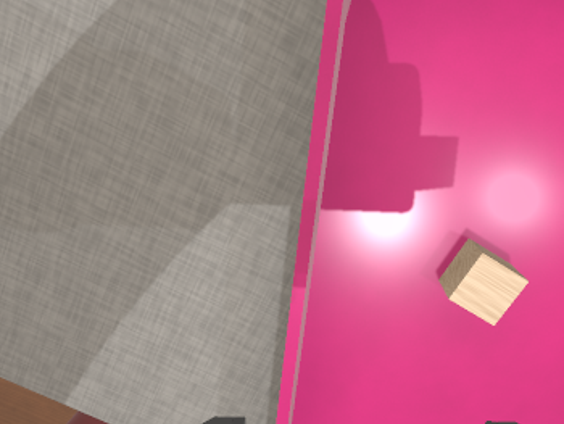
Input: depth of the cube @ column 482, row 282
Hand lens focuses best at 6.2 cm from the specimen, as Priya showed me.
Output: 21.3 cm.
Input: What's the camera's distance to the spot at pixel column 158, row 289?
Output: 26.5 cm.
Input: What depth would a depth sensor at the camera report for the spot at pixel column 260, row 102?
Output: 23.9 cm.
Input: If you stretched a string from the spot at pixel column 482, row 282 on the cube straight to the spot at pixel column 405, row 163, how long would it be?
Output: 6.7 cm.
